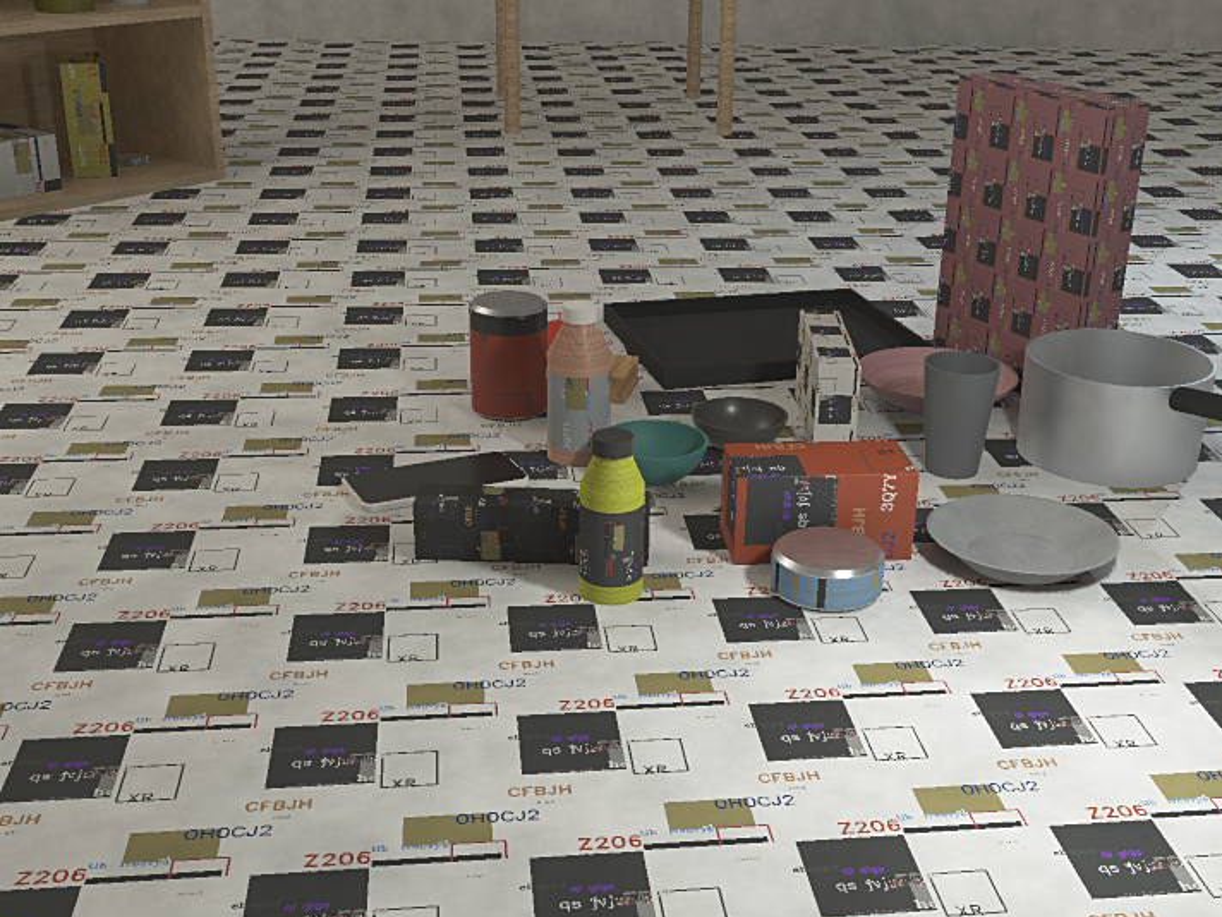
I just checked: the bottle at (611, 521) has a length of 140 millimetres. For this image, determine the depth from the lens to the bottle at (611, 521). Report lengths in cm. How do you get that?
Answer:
Actual span = 14.0 cm (as stated)
Opposite edges: (612, 428), (612, 605)
Apparent span = 605 - 428 = 177 px
Focal length ~ 1580 px
Depth = focal length * actual span / apparent span = 1580 * 14.0 / 177 = 125.0 cm
